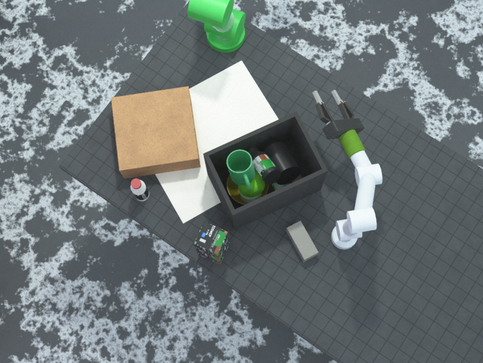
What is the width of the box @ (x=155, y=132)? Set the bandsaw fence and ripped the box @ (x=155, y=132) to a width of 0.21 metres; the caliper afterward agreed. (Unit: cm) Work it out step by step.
True size = 21.0 cm (from the question)
So the width is 21.0 cm.
